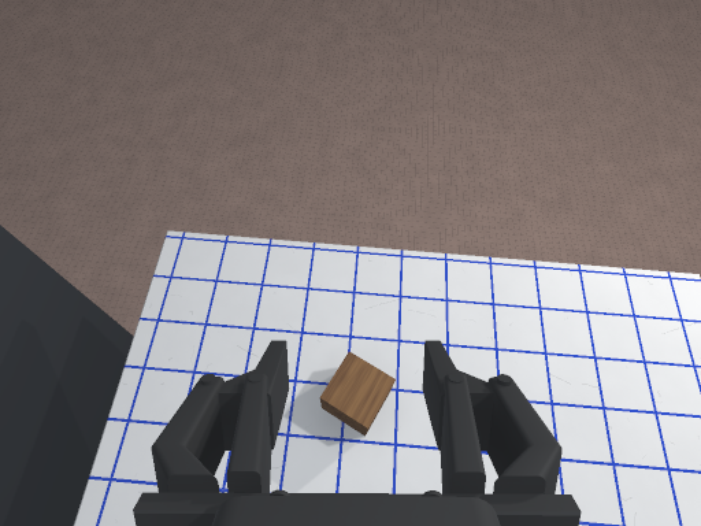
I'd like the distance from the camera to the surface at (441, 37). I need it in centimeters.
~174.5 cm
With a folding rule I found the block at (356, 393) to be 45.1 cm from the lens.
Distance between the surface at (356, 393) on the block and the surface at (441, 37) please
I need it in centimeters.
~168.6 cm
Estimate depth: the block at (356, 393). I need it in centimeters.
45.1 cm
